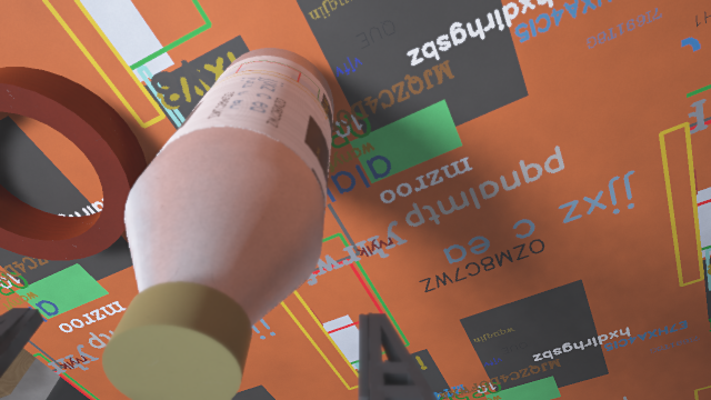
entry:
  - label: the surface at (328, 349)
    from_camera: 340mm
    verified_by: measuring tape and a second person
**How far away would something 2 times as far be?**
680mm

